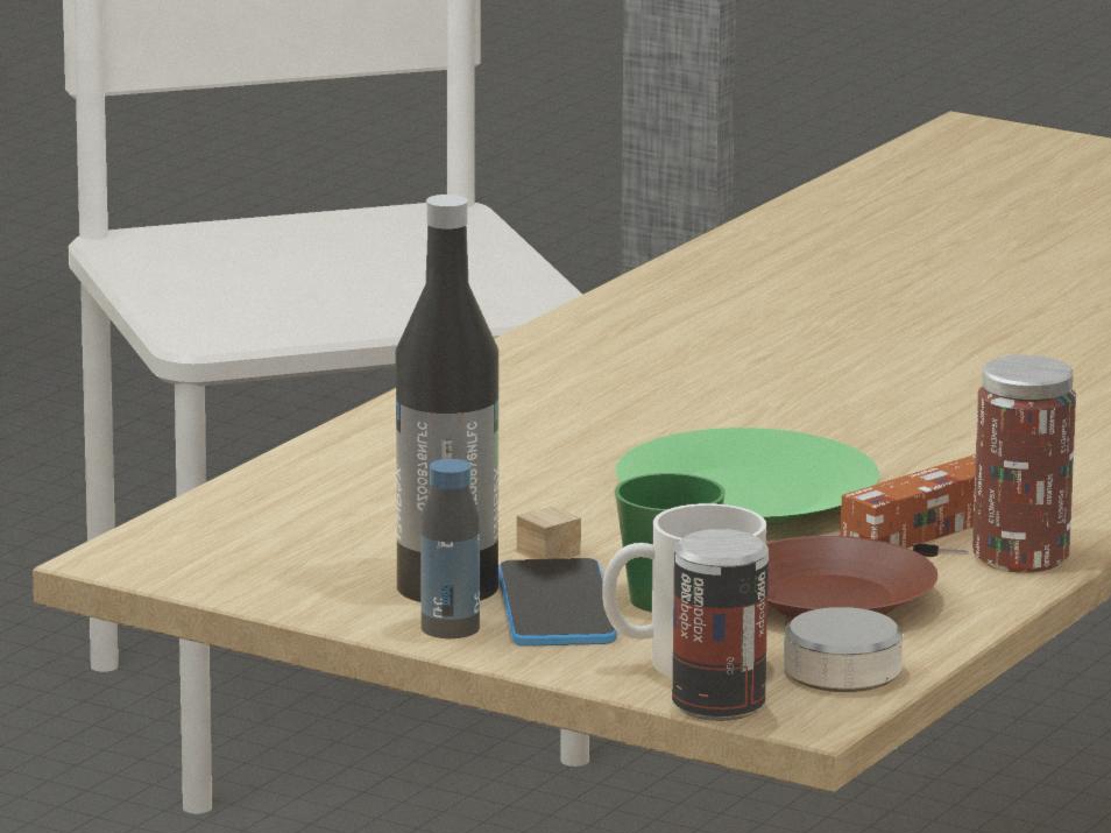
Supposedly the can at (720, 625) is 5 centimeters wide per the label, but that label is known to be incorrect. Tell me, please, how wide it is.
The true width of the can at (720, 625) is 7 centimeters.
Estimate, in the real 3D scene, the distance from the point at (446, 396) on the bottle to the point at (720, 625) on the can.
The 3D distance between the point at (446, 396) on the bottle and the point at (720, 625) on the can comes to 31 centimeters.
